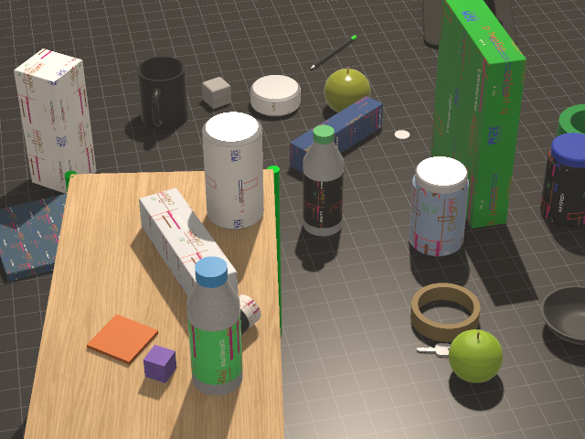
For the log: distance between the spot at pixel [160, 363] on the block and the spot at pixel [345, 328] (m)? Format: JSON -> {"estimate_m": 0.5}
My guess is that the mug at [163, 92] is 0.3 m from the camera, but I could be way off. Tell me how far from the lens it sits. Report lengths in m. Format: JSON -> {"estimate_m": 2}
